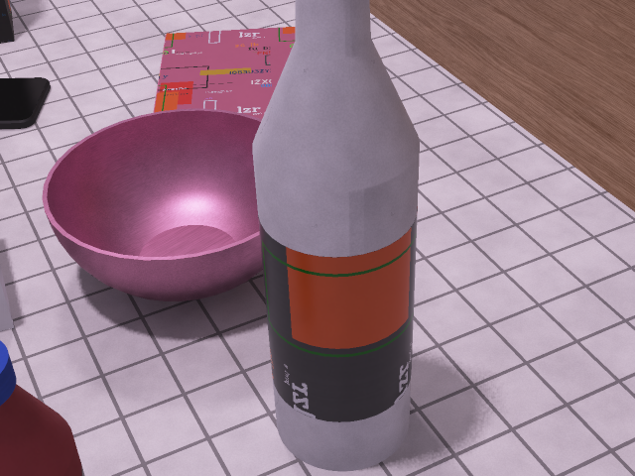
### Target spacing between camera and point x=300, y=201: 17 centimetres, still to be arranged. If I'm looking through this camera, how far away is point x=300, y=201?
The z-distance from the camera to point x=300, y=201 is 41.8 centimetres.

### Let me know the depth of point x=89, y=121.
The distance from the camera to point x=89, y=121 is 82.5 centimetres.

